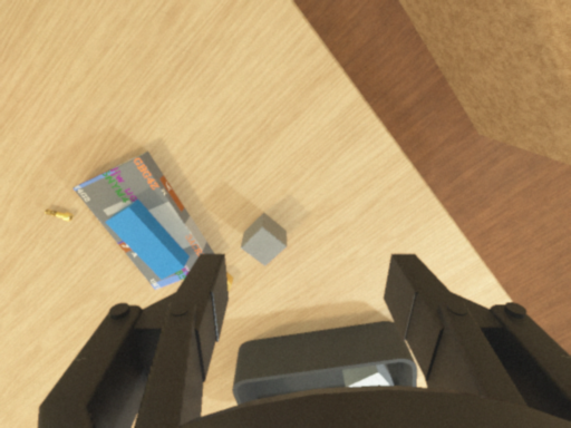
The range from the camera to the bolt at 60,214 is 32.1 cm.
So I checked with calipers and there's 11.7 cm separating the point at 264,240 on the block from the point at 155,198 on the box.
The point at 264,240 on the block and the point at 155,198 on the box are 11.7 cm apart.
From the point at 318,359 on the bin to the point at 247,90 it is 32 cm.
